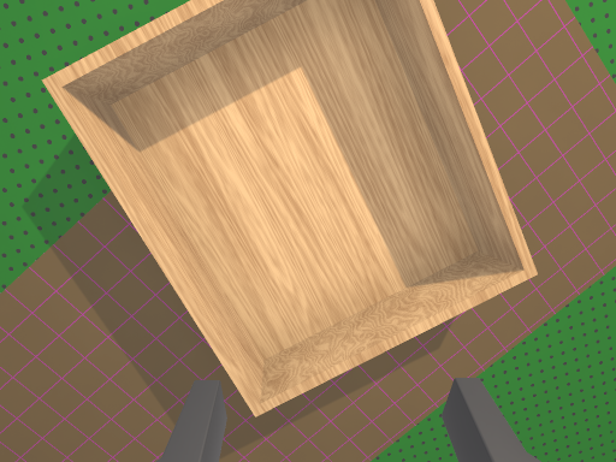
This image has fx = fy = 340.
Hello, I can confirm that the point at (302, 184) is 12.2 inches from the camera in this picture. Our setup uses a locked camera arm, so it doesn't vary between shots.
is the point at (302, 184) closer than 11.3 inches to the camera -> No.
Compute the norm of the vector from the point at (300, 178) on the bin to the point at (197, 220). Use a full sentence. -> The straight-line distance between the point at (300, 178) on the bin and the point at (197, 220) is 4 inches.
